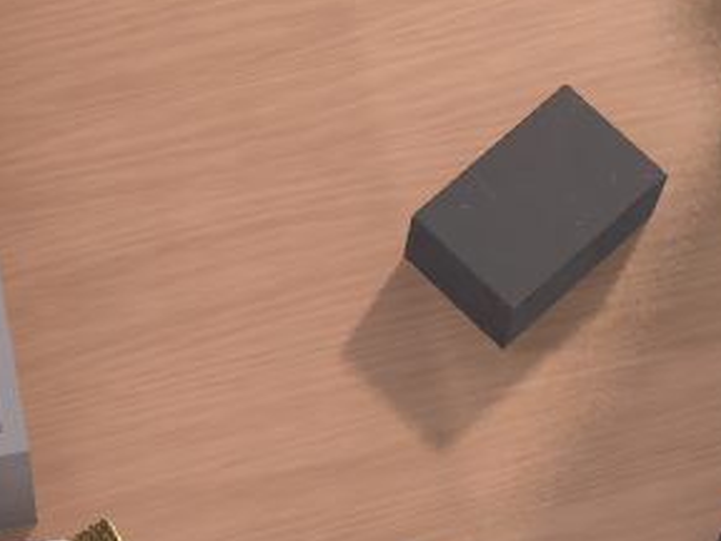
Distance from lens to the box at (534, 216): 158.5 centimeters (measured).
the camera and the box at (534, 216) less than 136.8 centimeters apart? no
